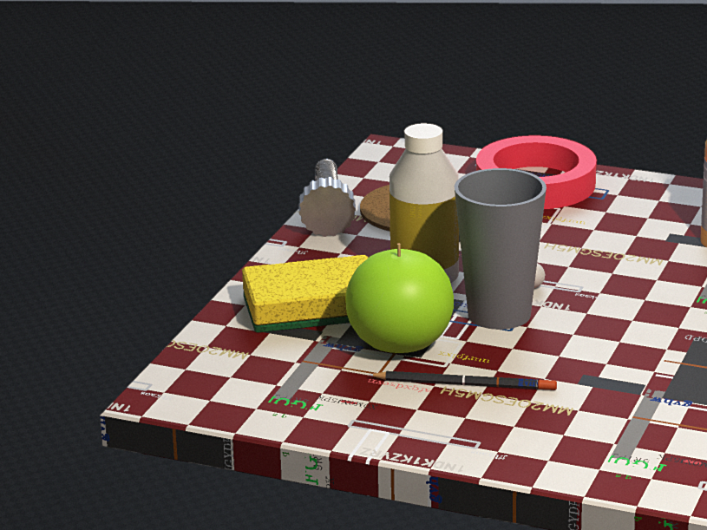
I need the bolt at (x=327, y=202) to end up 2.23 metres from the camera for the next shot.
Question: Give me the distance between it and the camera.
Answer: 1.96 metres

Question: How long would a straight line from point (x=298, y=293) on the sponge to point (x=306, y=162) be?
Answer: 2 metres

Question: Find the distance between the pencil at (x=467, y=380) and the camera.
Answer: 1.73 metres

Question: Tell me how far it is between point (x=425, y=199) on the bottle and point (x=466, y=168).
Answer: 0.25 metres

